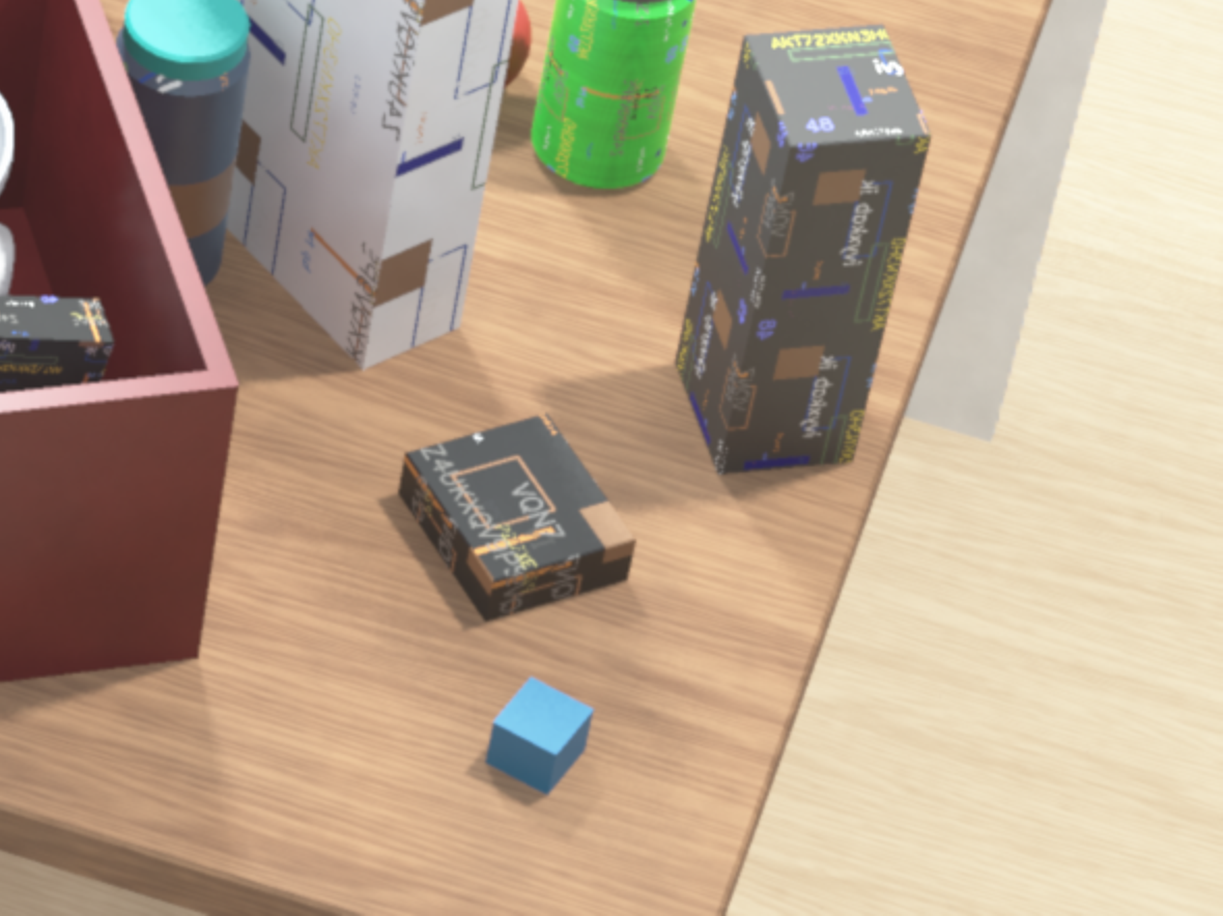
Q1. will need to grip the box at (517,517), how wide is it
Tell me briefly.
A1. Close to 0.08 m.

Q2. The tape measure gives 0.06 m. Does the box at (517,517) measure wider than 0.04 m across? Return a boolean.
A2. True

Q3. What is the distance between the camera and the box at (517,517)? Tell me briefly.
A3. Depth: 2.27 m.

